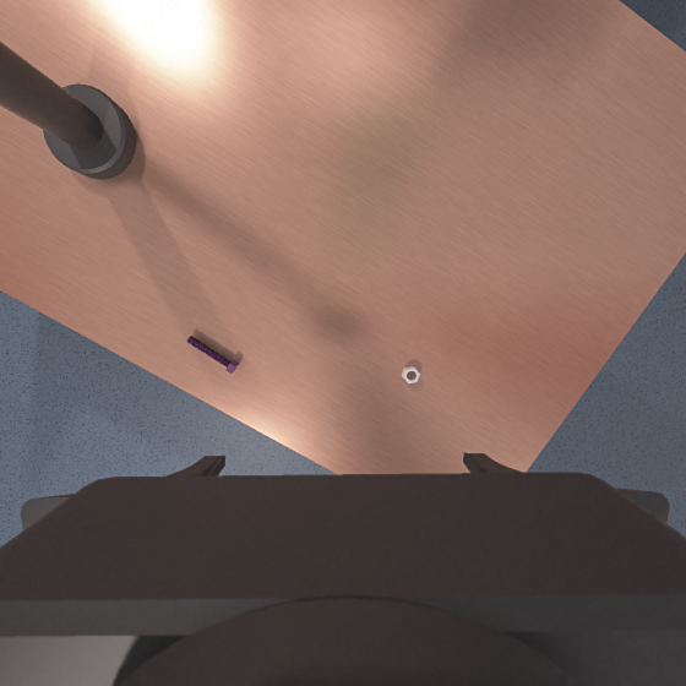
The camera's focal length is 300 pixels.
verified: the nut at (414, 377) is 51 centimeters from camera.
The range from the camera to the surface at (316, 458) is 54 centimeters.
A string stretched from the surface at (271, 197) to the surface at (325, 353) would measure 27 centimeters.
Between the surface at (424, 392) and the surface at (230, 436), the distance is 127 centimeters.
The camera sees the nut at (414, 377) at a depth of 51 centimeters.
